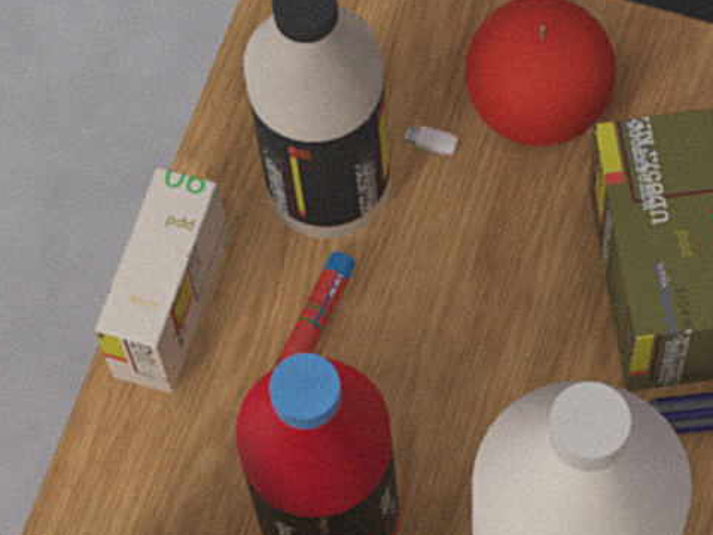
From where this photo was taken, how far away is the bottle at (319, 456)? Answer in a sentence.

The distance between the lens and the bottle at (319, 456) is 1048 millimetres.

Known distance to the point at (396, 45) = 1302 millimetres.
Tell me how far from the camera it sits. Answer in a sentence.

The z-distance from the camera to the point at (396, 45) is 1302 millimetres.

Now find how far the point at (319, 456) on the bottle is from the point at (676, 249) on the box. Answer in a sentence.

Going straight from the point at (676, 249) on the box to the point at (319, 456) on the bottle covers 228 millimetres.

